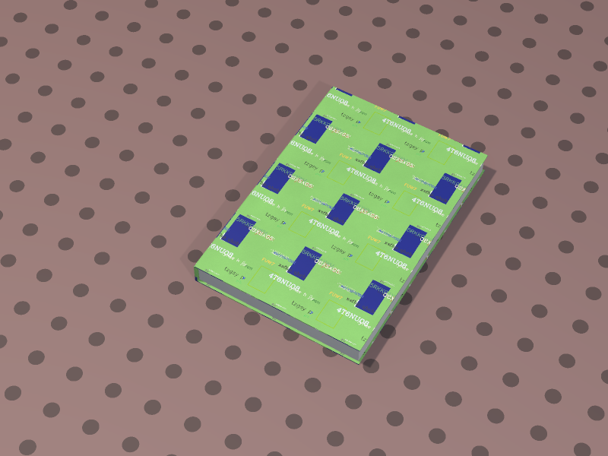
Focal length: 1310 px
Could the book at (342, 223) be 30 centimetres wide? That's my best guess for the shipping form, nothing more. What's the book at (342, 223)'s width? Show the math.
Depth ≈ 95.5 cm
Edge pixels: (268, 170), (420, 269)
Apparent size = √((420 - 268)² + (269 - 170)²) = 181 px
True size = depth · apparent size / focal length = 95.5 · 181 / 1310 = 13.2 cm
